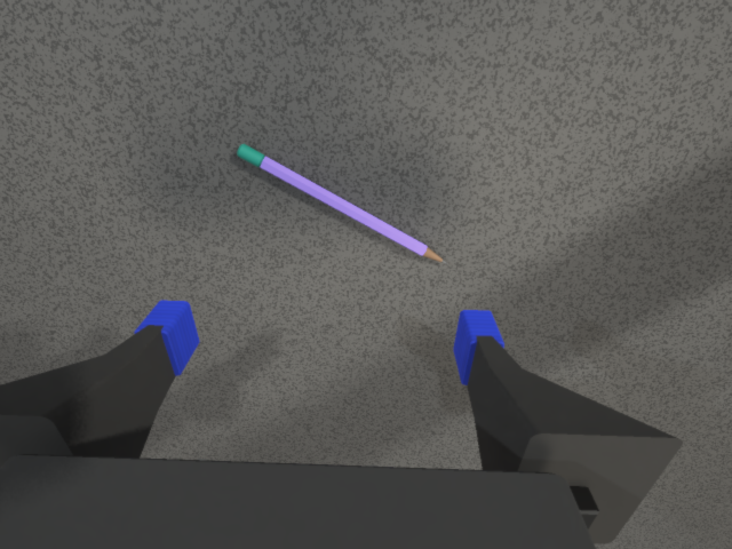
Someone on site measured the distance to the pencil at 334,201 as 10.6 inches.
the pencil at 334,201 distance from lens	10.6 inches
